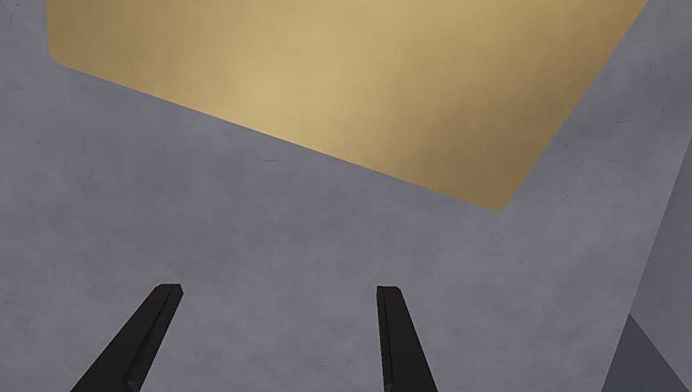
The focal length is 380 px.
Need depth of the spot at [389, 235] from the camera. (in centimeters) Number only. 50.6
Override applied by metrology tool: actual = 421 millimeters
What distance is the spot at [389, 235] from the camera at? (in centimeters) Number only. 42.1
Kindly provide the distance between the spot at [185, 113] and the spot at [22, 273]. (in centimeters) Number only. 33.5
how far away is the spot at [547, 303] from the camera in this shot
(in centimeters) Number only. 46.5
